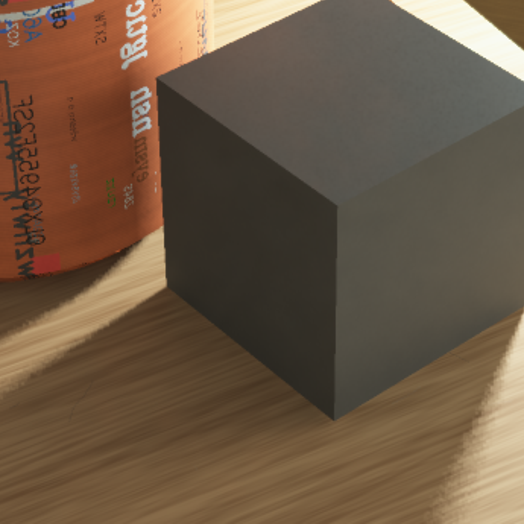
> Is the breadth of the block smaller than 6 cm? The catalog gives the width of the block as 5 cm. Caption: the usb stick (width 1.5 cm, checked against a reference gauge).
Yes.
